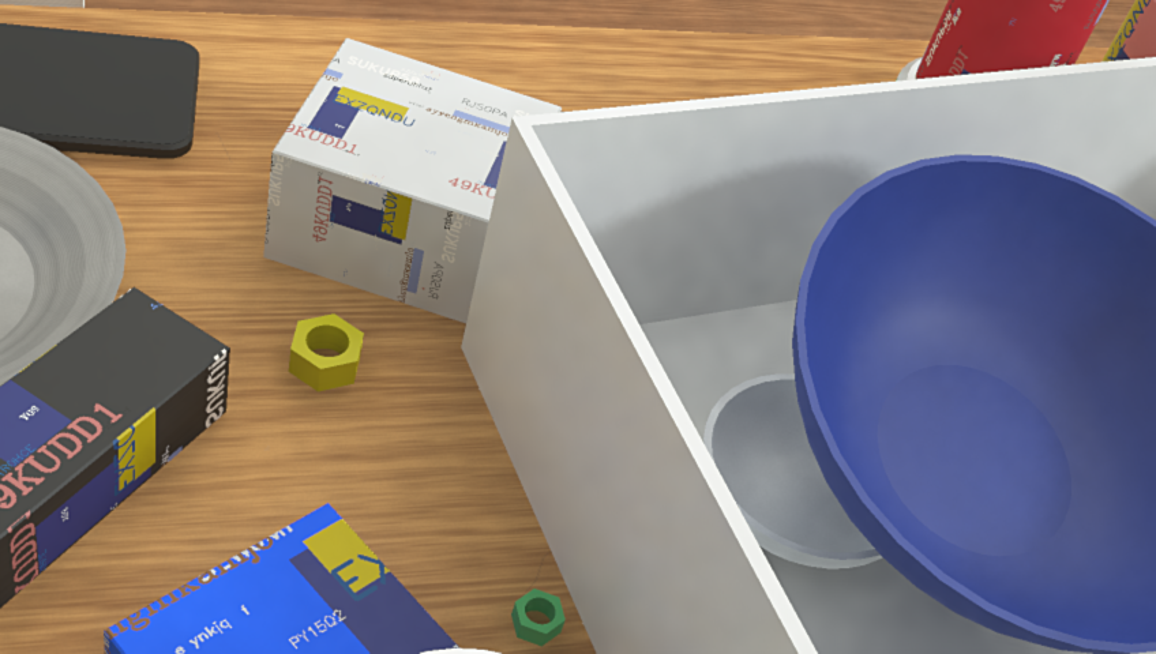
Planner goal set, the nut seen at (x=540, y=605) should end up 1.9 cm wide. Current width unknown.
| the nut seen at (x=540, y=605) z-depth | 53.4 cm. |
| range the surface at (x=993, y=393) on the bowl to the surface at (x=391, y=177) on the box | 25 cm. |
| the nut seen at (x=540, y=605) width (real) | 1.8 cm. |
